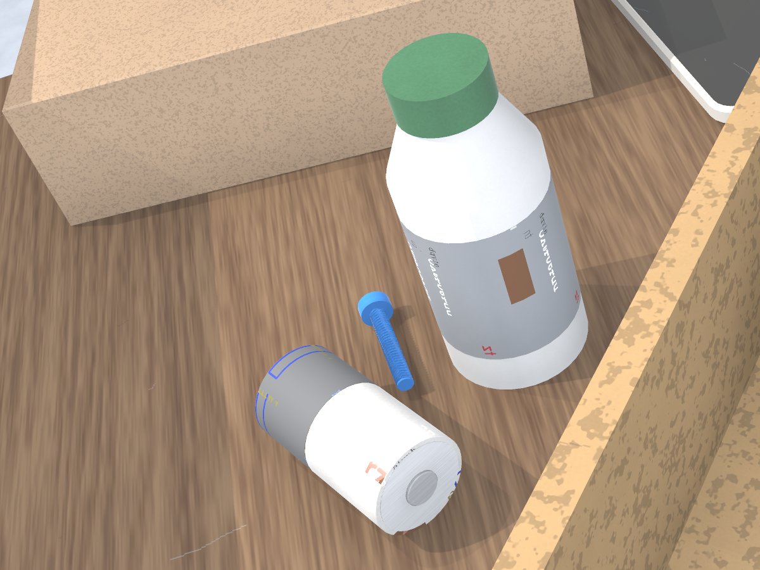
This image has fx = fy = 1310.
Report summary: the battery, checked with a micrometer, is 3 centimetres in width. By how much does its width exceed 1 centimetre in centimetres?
2 centimetres
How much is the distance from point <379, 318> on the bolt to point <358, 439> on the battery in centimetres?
About 7 centimetres
